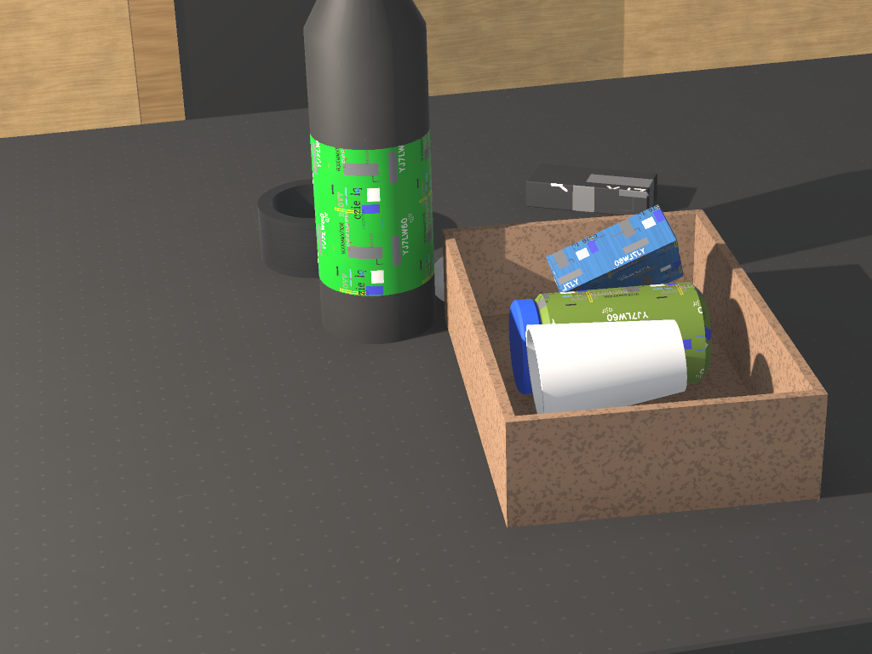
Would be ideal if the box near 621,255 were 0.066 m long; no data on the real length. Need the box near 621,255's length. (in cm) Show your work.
Depth ≈ 123.6 cm
Endpoints: (560, 291), (675, 238)
Apparent size = √((675 − 560)² + (291 − 238)²) = 127 px
Focal length ≈ 1780 px
Real size = depth × apparent size ÷ focal length = 123.6 × 127 ÷ 1780 = 8.8 cm
